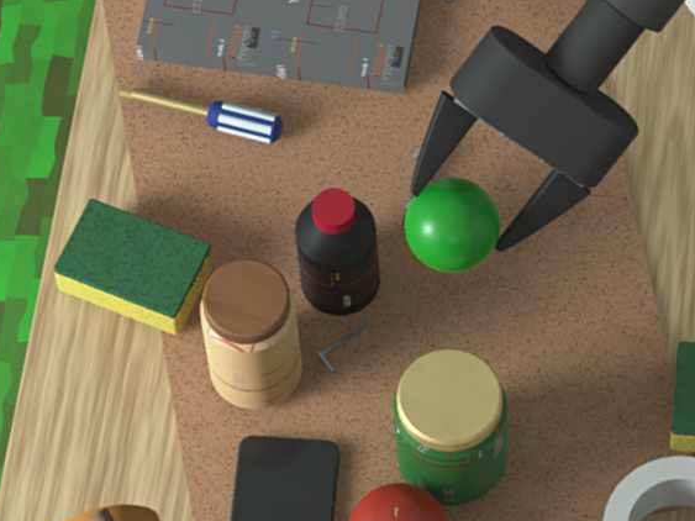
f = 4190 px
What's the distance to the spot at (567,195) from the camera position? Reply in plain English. 291 centimeters from the camera.
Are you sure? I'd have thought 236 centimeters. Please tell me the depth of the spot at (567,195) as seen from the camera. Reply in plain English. The depth is 291 centimeters.
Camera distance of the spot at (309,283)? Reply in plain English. 304 centimeters, roughly.
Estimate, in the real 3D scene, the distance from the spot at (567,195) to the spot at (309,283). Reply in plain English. About 23 centimeters.
